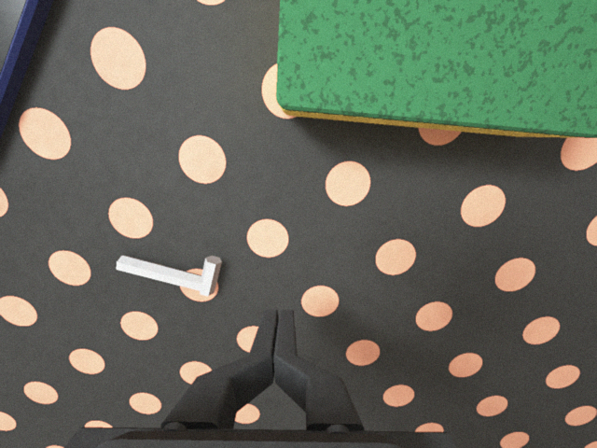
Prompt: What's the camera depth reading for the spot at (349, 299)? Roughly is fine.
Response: Approximately 15 centimetres.

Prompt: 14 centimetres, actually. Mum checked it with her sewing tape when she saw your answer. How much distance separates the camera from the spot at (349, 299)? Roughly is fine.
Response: 14 centimetres from the camera.

